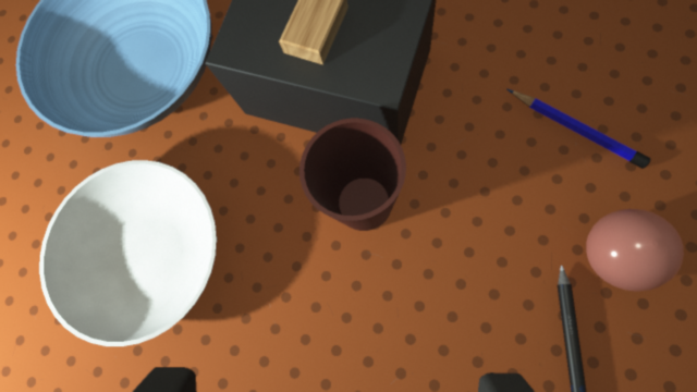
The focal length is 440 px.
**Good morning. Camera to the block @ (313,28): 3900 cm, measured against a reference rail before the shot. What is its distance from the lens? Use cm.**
About 29.3 cm, going by the photo. Is 3900 cm a typo?

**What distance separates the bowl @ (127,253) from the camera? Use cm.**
37.5 cm.

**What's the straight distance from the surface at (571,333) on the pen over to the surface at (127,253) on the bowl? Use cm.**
35.5 cm.

